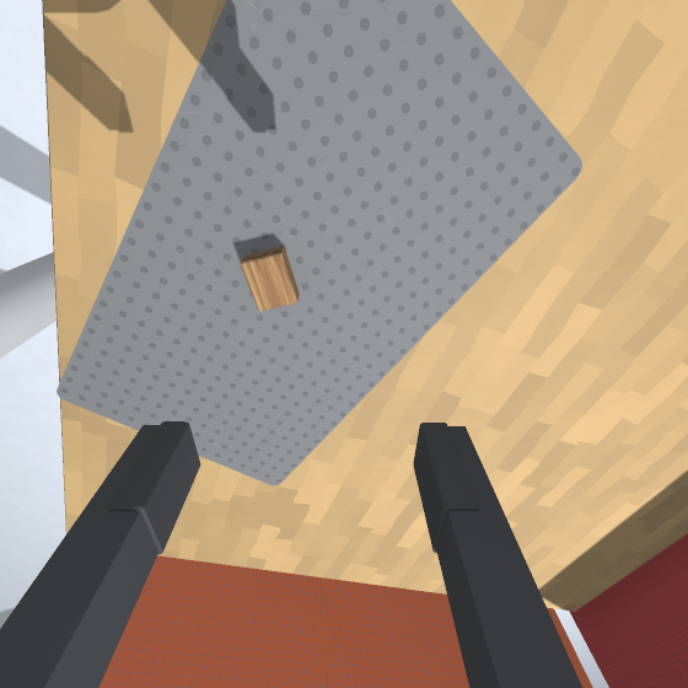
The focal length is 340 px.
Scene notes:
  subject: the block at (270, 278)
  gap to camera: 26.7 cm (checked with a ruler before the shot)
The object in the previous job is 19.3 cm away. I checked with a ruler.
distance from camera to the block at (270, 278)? 26.7 cm
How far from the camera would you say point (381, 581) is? 55.8 cm
